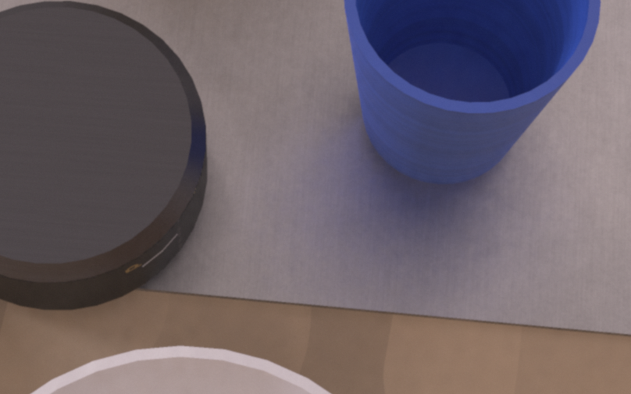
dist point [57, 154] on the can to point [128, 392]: 2.7 in
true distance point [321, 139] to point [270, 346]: 2.6 in
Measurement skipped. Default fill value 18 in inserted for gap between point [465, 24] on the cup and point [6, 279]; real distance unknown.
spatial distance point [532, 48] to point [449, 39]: 1.4 in
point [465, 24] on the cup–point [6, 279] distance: 6.1 in
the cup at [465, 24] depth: 22.2 in
